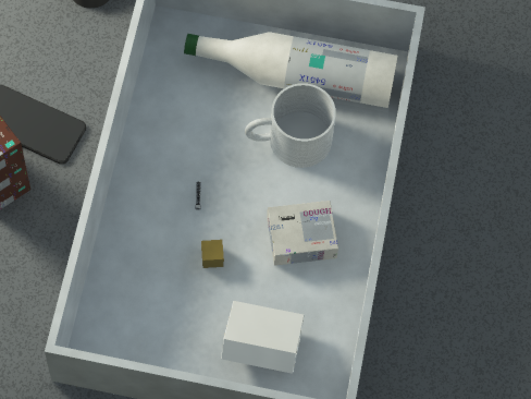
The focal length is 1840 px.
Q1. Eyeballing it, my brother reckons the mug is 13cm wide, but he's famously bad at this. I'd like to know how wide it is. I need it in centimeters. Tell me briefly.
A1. It measures about 11cm.

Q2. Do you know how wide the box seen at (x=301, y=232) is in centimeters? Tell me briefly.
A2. That'd be about 9cm.

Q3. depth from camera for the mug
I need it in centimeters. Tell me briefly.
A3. Depth: 263cm.

